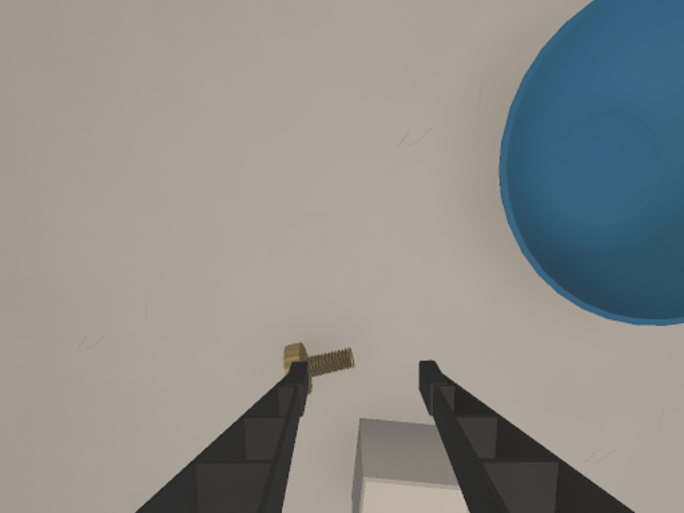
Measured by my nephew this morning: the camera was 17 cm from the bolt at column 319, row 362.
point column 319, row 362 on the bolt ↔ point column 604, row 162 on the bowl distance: 16 cm.
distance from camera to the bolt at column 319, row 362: 17 cm.
